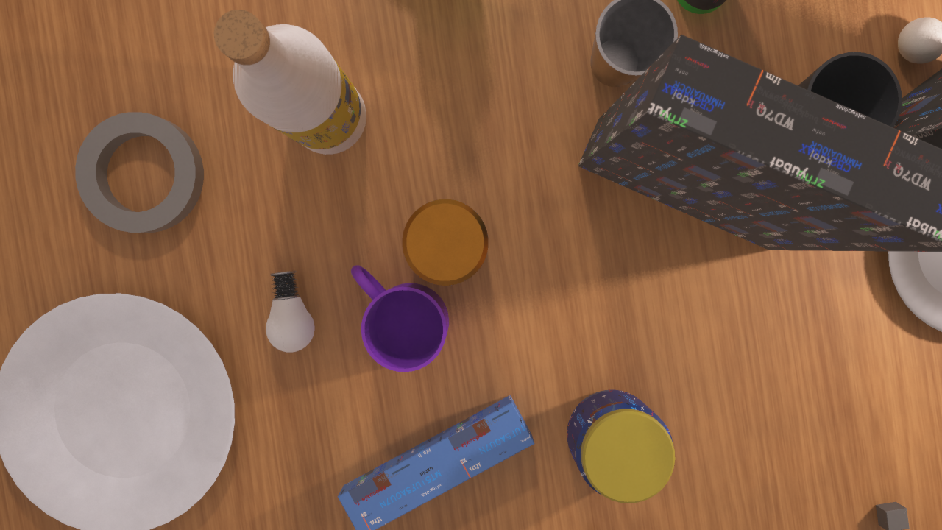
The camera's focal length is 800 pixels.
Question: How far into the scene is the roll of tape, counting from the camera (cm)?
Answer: 76.9 cm

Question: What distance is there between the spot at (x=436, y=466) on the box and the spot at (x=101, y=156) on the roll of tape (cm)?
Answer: 43.8 cm

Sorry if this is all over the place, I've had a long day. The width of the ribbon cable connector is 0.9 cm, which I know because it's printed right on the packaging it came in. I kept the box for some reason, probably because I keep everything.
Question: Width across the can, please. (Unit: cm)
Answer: 7.3 cm

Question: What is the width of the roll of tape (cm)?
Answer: 12.1 cm

